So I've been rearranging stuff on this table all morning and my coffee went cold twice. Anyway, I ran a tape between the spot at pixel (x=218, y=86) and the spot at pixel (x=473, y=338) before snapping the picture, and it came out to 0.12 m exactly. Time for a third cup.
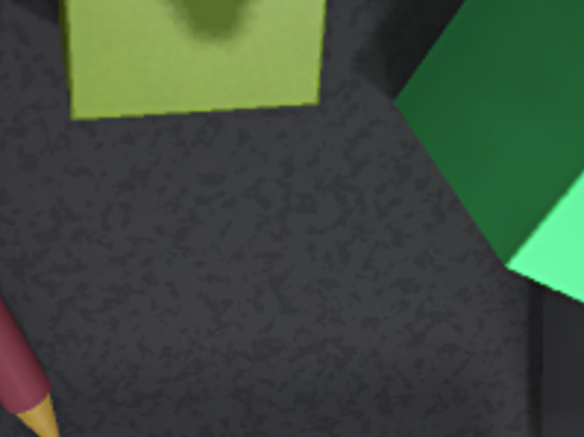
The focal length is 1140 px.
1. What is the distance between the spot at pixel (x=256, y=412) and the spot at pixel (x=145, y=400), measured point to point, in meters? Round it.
~0.03 m
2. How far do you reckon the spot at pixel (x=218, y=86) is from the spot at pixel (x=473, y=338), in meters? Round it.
0.12 m
